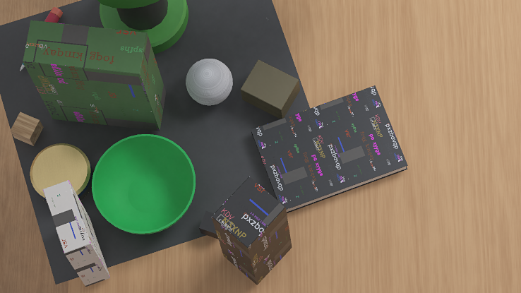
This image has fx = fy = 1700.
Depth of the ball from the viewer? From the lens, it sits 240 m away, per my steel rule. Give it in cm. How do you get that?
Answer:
240 m can't be right, so I'll go by the picture.
True span: about 6.5 cm
Opposite edges: (186, 81), (232, 81)
Span in pixels = 232 - 186 = 46 px
Depth = focal length * true span / span in pixels = 1700 * 6.5 / 46 = 240.2 cm
